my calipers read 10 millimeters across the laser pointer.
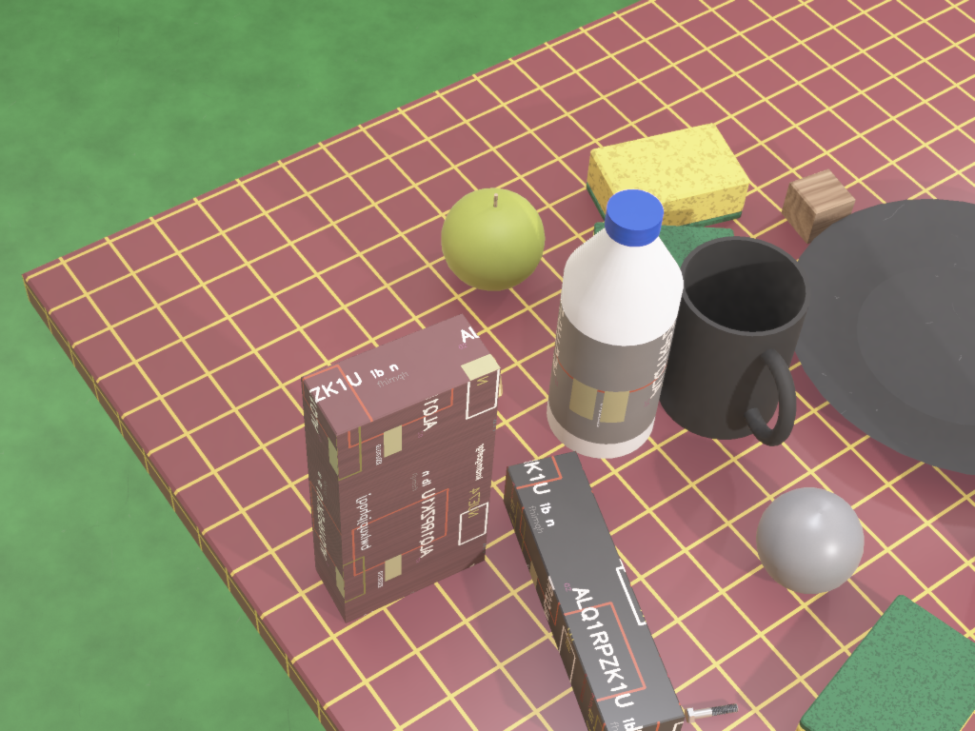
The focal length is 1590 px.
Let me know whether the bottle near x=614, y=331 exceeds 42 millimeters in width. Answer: yes
